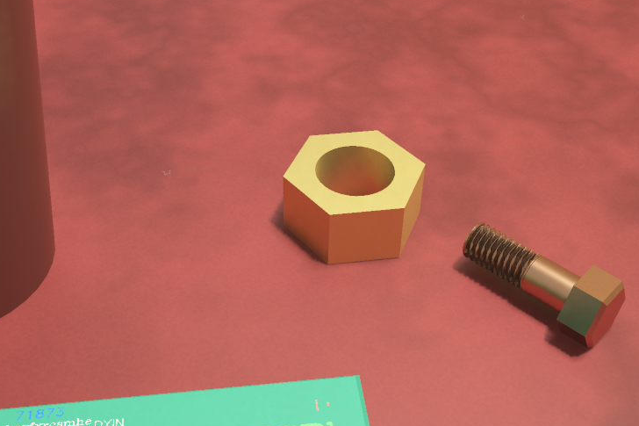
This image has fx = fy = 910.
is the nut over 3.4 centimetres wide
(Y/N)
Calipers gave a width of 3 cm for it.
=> N
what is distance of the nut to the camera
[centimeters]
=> approximately 18.8 centimetres
